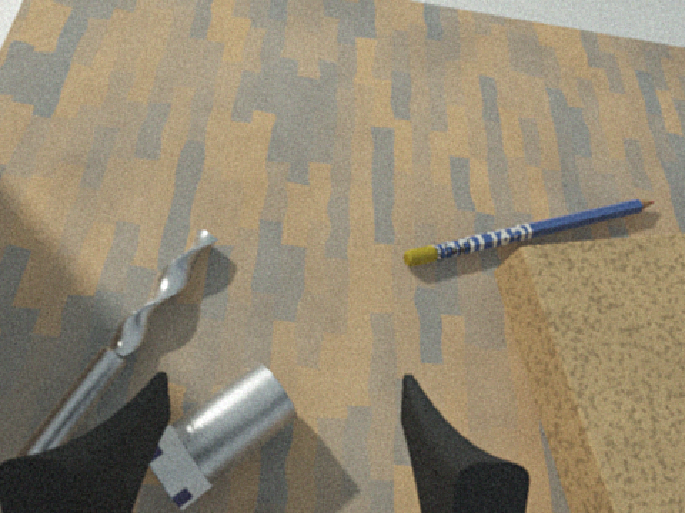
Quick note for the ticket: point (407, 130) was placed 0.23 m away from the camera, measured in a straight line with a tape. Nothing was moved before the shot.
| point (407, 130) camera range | 0.23 m. |
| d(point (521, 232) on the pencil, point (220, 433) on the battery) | 0.14 m. |
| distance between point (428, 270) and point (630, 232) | 0.1 m. |
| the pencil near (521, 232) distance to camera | 0.21 m. |
